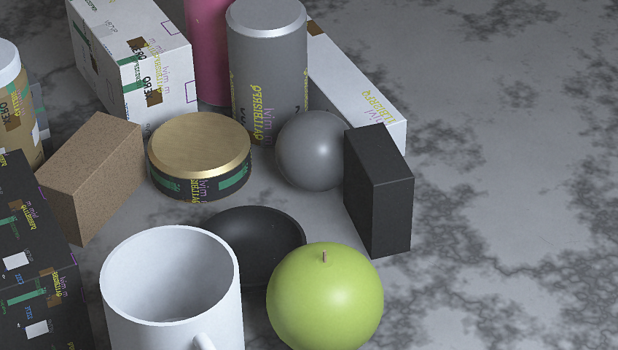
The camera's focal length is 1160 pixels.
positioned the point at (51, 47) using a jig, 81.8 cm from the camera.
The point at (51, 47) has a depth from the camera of 81.8 cm.
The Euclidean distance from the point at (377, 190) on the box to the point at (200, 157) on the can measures 12.2 cm.
